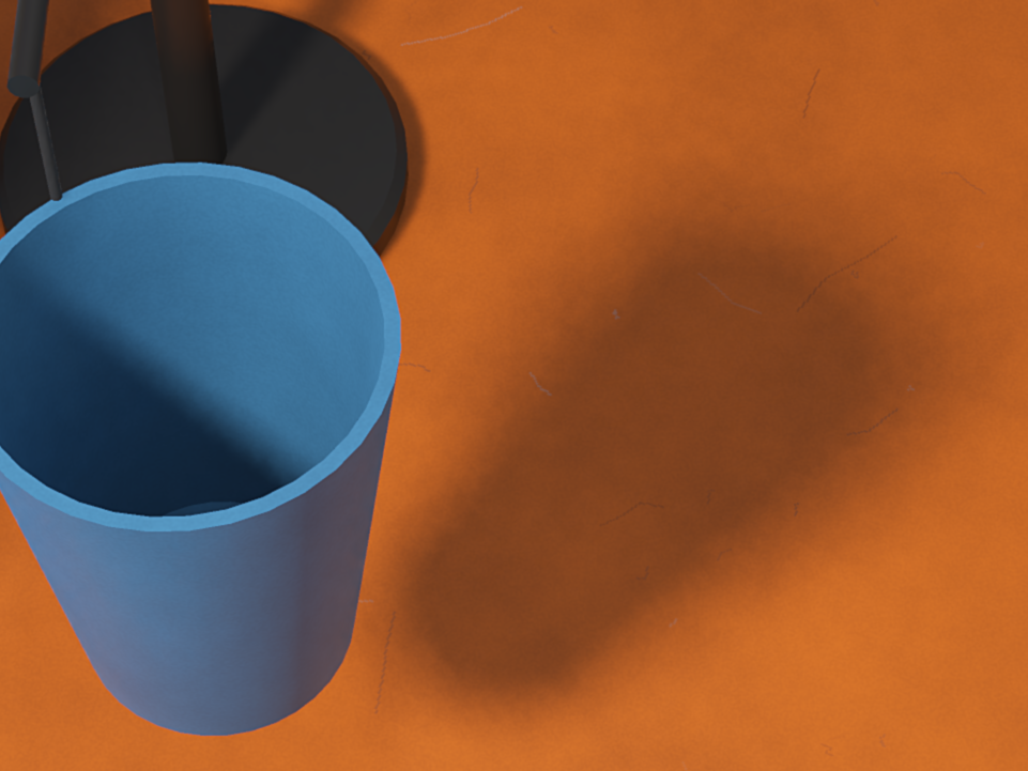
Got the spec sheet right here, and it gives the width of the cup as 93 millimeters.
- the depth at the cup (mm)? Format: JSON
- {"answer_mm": 711}
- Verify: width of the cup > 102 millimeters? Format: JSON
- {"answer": false}
